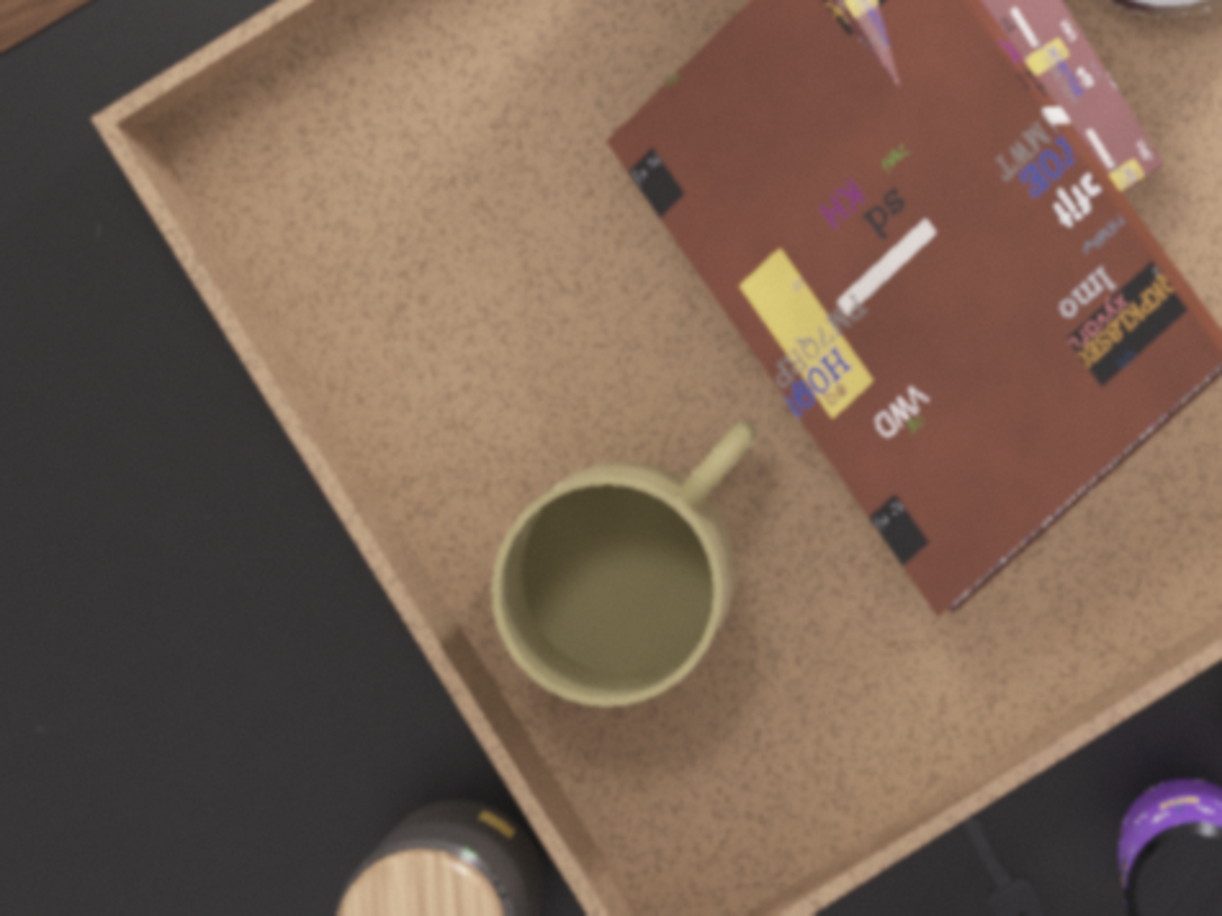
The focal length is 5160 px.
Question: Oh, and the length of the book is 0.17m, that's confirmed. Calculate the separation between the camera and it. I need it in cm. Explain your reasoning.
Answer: Real span = 17.0 cm (as stated)
Edges: (742, 11), (1092, 491)
Apparent span = √((1092 − 742)² + (491 − 11)²) = 594 px
Distance = focal length × real span ÷ apparent span = 5160 × 17.0 ÷ 594 = 147.7 cm
